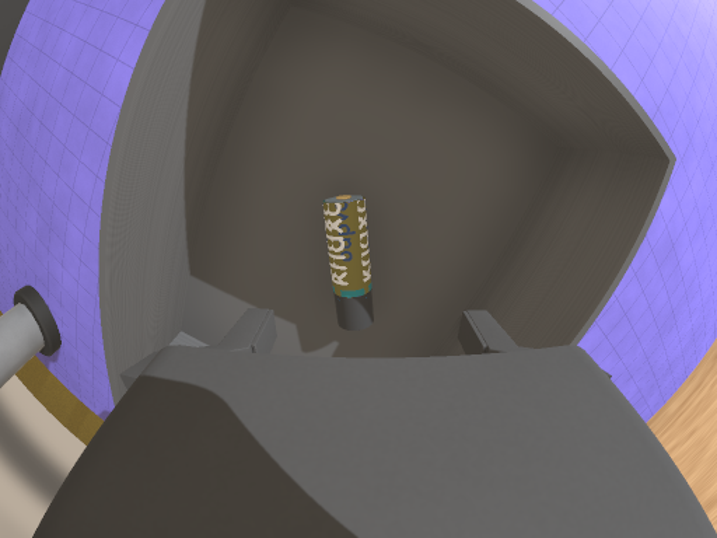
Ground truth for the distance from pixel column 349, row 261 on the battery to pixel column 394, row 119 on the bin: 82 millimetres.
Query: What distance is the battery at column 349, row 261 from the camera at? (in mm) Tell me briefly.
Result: 156 millimetres from the camera.
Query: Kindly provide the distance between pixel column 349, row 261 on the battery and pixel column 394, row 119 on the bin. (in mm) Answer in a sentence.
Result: It comes to 82 millimetres.
